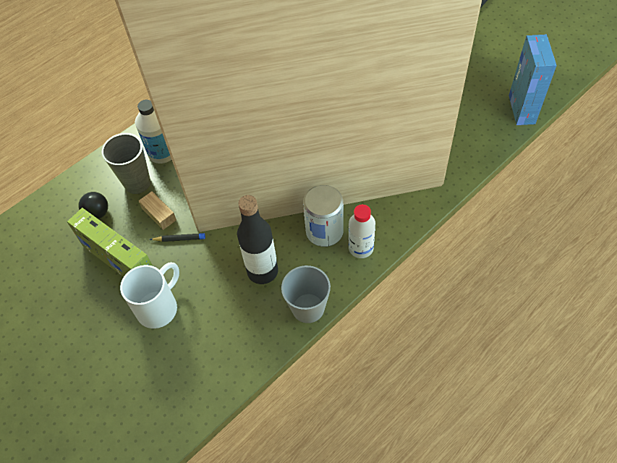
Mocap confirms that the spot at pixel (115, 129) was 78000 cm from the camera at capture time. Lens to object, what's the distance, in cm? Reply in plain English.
I think there's been a mix-up: it looks like 262.9 cm, not 78000 cm.
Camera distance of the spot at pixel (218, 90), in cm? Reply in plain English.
It's 103.1 cm away.
